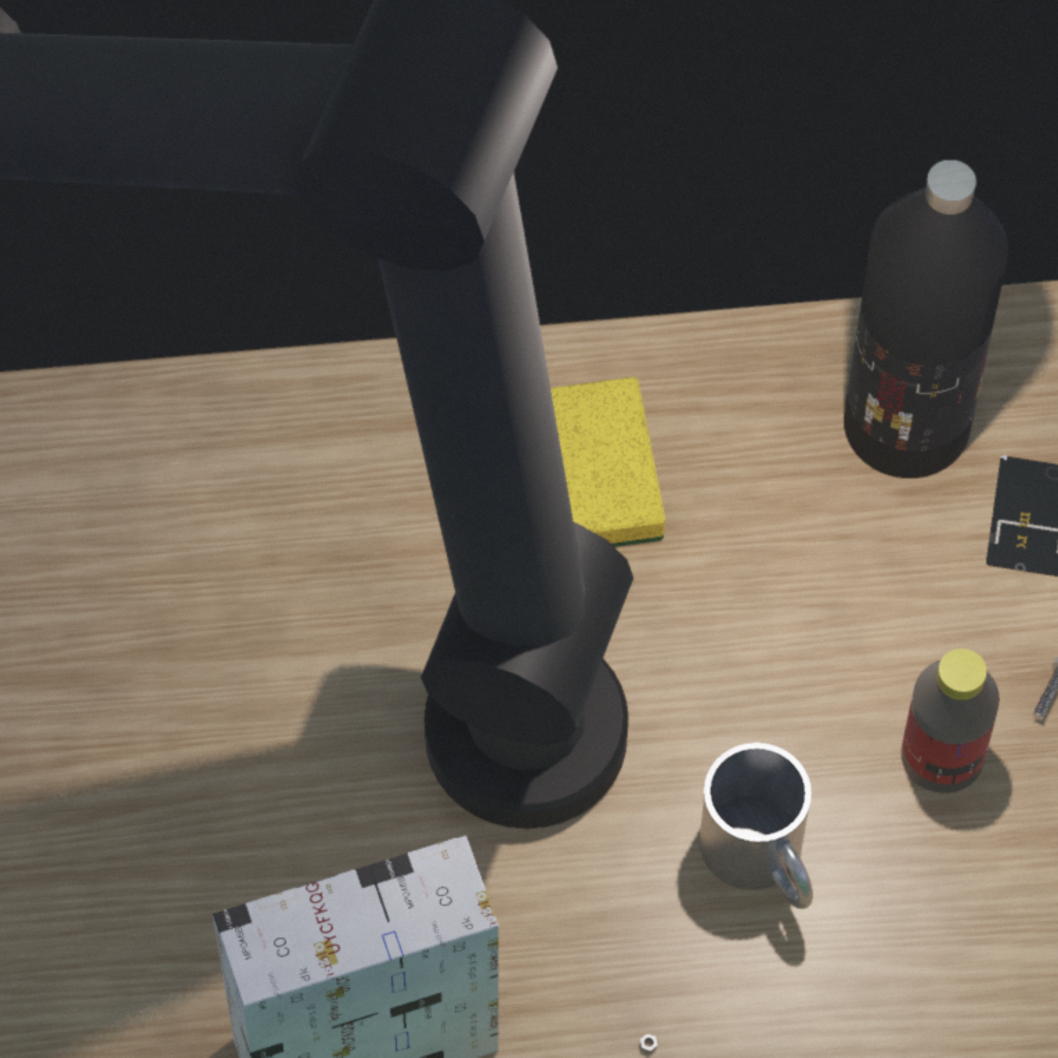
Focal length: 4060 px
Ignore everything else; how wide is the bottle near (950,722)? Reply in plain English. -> In reality, the bottle near (950,722) is 0.2 feet wide.
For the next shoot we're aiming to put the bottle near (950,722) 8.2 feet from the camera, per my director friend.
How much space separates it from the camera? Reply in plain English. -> The distance from the camera to the bottle near (950,722) is 8.5 feet.
